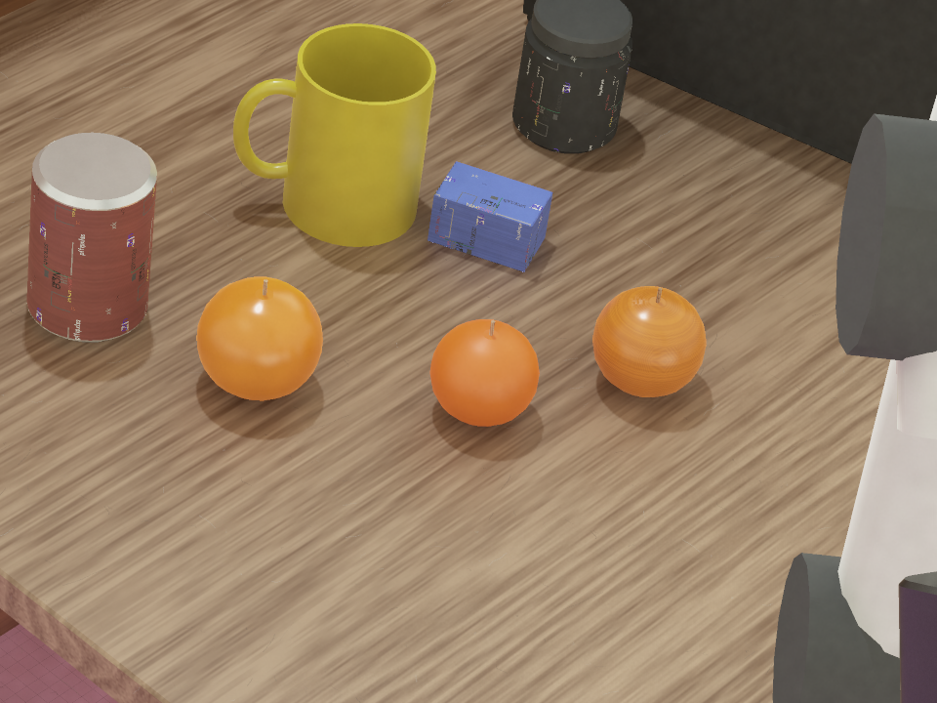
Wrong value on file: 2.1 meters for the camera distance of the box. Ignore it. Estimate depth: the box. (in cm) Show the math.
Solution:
Real size ≈ 7.6 cm
Edges: (434, 198), (544, 234)
Size in the image = √((544 - 434)² + (234 - 198)²) = 116 px
Focal length ≈ 3160 px
Distance = focal length · real size / size in the image = 3160 · 7.6 / 116 = 207.0 cm
